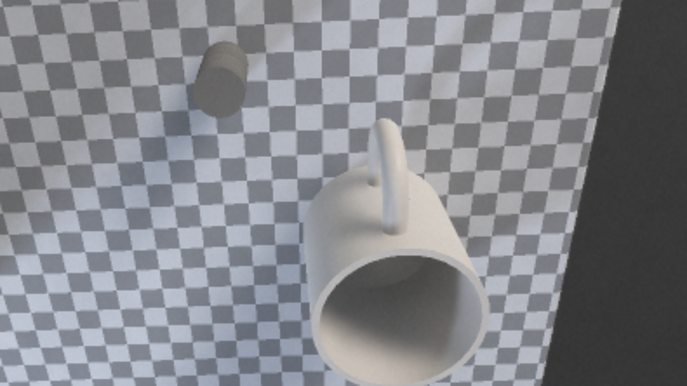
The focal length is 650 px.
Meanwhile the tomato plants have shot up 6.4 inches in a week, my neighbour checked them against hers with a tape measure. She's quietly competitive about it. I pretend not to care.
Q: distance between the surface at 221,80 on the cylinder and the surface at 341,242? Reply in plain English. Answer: ~3.1 inches
